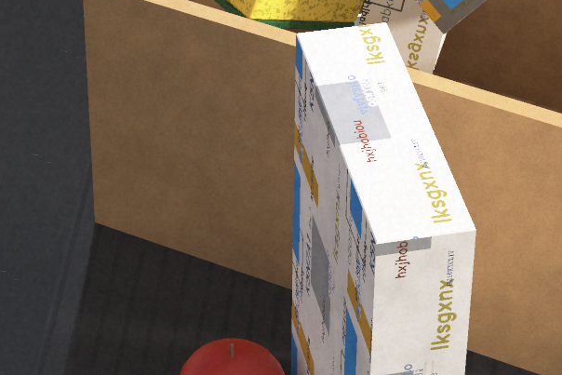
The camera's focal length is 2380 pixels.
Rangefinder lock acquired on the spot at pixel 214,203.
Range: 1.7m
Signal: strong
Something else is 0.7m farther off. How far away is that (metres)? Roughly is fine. 2.4m
